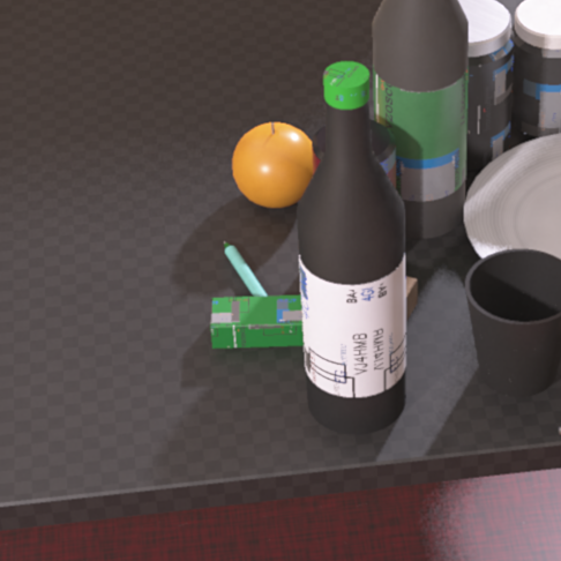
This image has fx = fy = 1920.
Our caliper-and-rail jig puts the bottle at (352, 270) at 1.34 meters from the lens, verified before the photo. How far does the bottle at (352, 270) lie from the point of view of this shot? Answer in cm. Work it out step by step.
Depth ≈ 134.0 cm (as stated)
Answer: 134.0 cm
